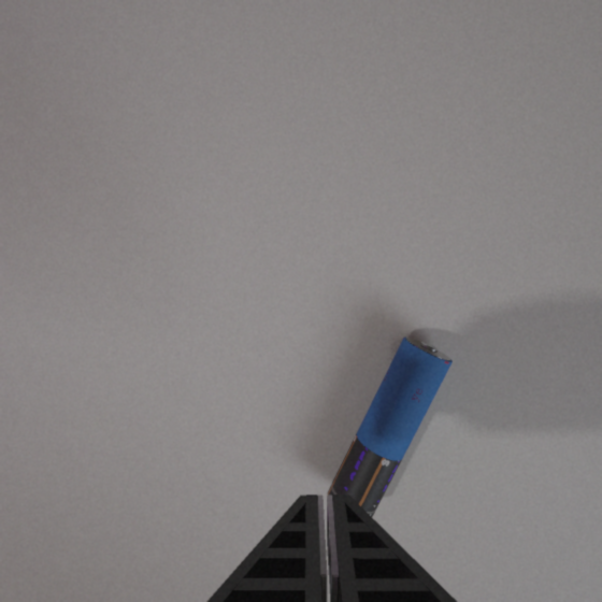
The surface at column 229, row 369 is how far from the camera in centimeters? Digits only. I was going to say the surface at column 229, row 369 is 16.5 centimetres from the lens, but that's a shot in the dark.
17.7

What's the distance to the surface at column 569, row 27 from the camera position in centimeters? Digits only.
15.8

